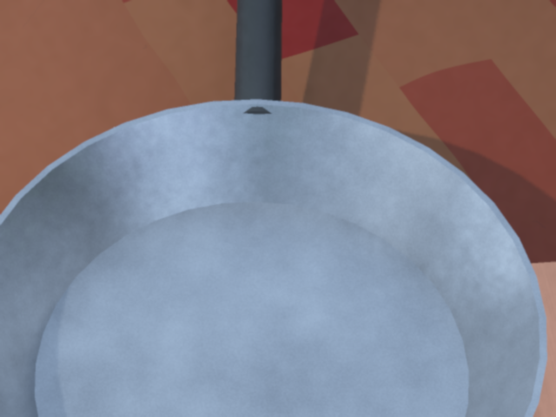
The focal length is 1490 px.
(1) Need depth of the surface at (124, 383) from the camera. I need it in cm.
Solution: 63.5 centimeters.
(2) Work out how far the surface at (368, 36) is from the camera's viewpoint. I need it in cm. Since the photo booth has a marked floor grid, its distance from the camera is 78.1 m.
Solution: About 78.1 centimeters, going by the photo. Is 78.1 m a typo?
